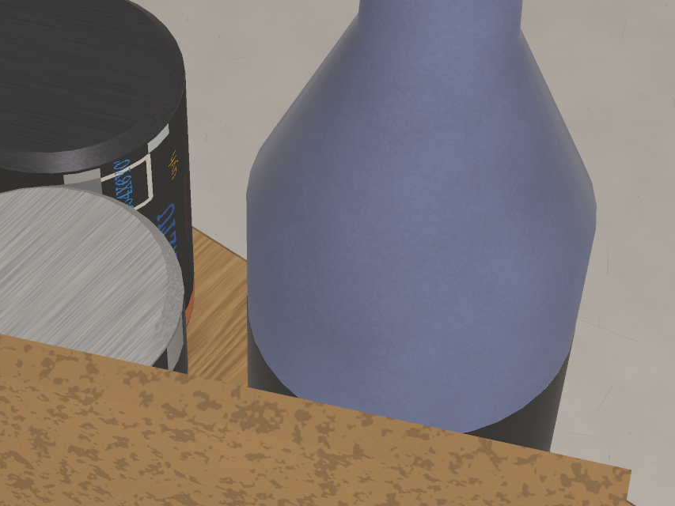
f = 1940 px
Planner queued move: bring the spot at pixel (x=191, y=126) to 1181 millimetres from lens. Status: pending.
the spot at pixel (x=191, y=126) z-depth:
1512 millimetres
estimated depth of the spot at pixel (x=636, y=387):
1368 millimetres
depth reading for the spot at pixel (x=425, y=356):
401 millimetres
